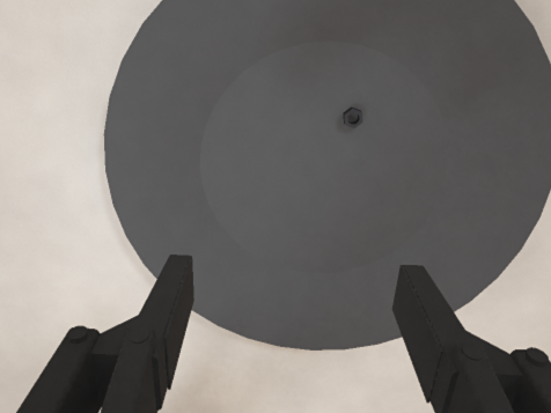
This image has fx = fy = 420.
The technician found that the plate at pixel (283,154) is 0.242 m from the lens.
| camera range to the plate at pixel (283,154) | 0.242 m |
